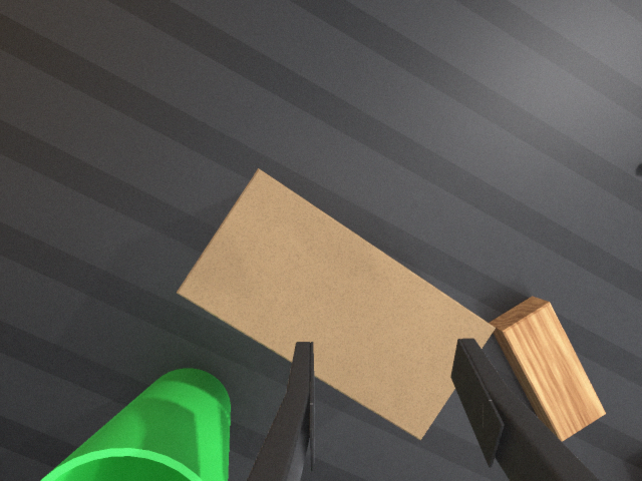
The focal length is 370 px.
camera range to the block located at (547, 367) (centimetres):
23.2
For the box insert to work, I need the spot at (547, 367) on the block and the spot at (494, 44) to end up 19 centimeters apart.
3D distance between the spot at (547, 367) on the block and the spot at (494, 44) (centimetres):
20.4
